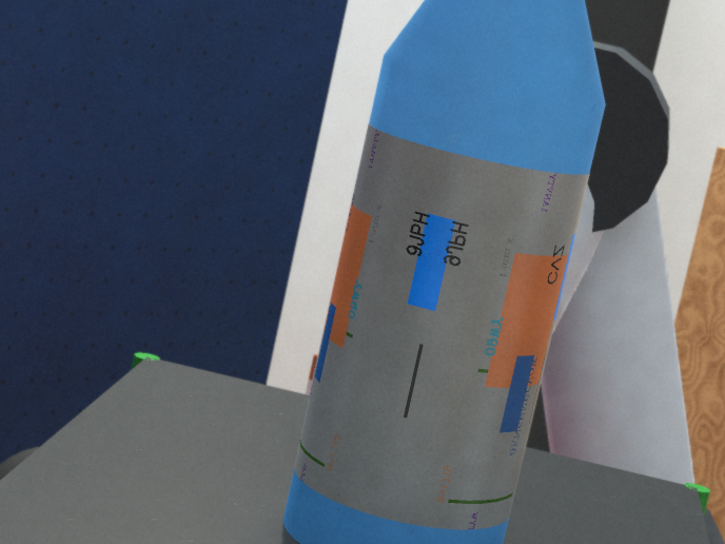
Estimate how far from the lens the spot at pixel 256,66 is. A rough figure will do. Around 62 inches.
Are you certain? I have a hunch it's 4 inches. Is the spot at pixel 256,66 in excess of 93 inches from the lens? No.
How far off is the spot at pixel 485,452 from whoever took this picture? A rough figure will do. Around 18 inches.
